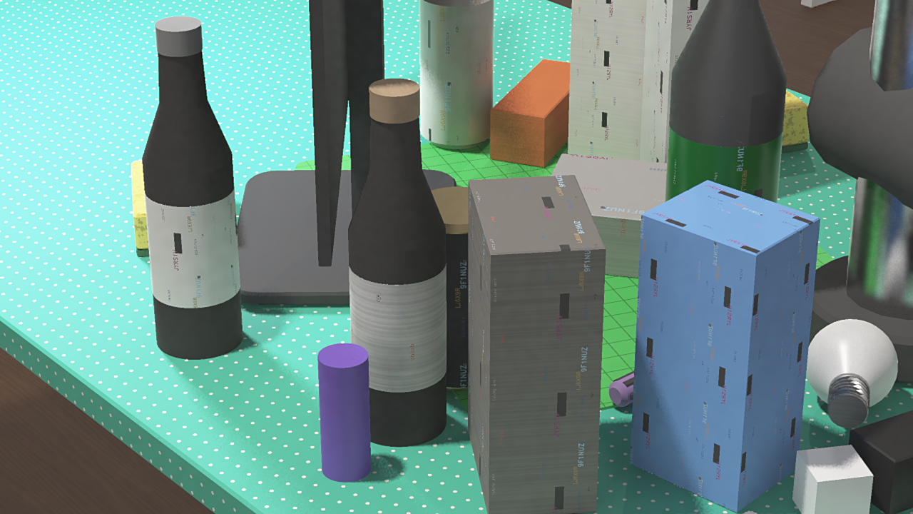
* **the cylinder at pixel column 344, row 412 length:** 8.7 cm
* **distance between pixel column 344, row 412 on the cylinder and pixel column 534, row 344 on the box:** 13.6 cm
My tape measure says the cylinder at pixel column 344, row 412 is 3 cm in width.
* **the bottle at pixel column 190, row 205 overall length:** 23.5 cm
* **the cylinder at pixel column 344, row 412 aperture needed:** 3 cm
